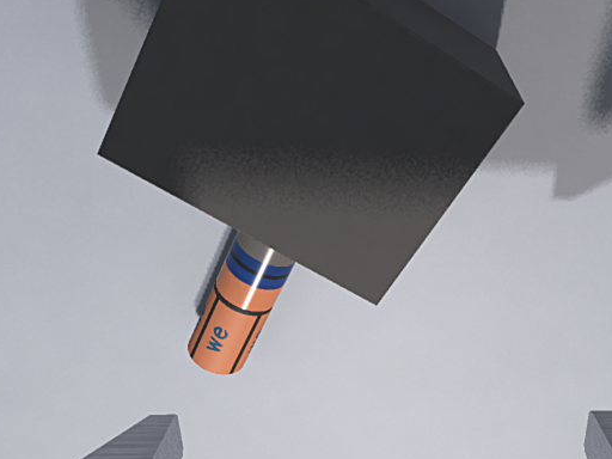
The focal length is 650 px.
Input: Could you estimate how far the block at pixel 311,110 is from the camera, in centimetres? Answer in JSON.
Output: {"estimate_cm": 9.6}
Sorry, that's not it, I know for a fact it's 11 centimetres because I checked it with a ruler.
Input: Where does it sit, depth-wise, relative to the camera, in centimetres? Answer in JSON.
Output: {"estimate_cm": 11}
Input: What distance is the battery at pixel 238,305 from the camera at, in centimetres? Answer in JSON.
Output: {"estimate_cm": 16.5}
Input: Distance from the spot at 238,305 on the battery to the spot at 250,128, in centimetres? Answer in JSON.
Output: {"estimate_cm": 6.4}
